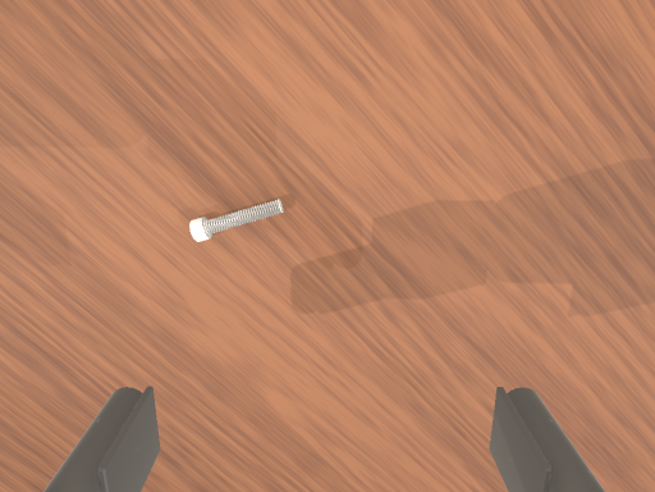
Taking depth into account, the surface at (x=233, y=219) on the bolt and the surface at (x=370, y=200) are 6cm apart.
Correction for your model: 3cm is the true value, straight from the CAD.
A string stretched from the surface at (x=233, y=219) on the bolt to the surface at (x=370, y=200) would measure 3cm.
